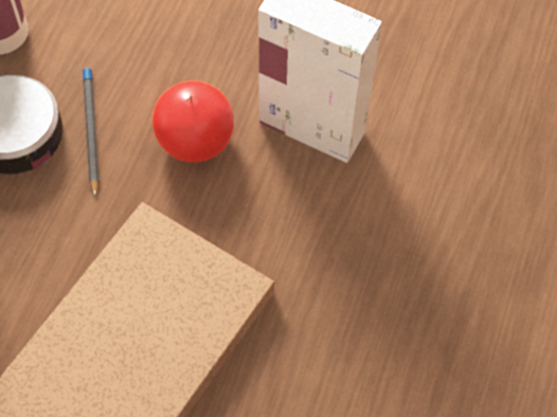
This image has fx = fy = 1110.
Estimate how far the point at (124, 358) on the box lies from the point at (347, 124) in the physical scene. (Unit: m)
About 0.265 m

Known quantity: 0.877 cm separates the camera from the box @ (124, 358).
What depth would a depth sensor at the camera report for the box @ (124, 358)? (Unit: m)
That 0.877 cm doesn't fit this picture. I'd estimate 0.877 m.

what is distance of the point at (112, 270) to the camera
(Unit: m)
About 0.911 m

